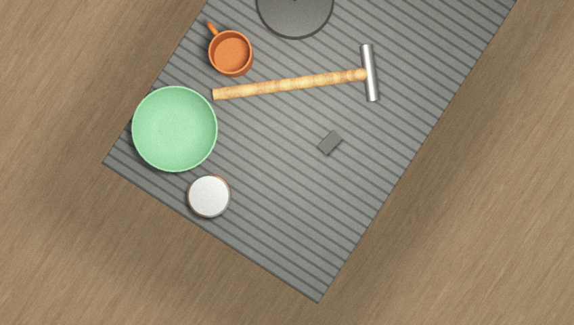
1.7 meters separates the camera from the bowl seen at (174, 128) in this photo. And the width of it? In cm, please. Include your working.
Distance = 170.0 cm, as given
Endpoints: (134, 115), (214, 142)
Size in the image = sqrt((214 - 134)**2 + (142 - 115)**2) = 84 px
Focal length ~ 890 px
Real size = distance * size in the image / focal length = 170.0 * 84 / 890 = 16.0 cm
